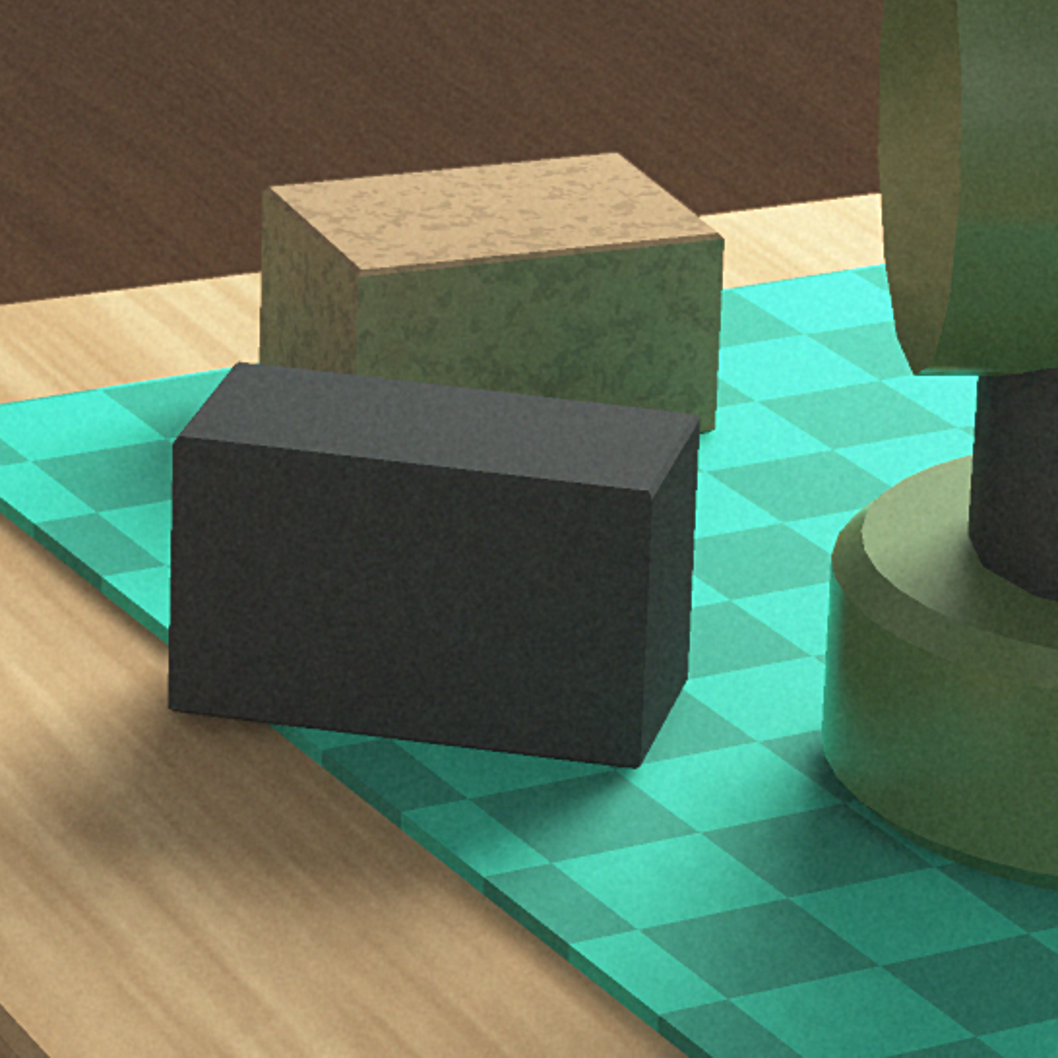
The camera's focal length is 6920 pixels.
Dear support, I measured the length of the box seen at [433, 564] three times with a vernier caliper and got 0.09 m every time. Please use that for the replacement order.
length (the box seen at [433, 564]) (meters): 0.09
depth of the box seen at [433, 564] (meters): 1.18
